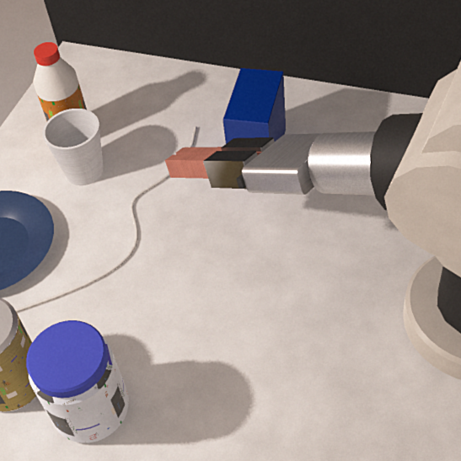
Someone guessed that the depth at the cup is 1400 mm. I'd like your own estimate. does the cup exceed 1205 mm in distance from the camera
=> No.
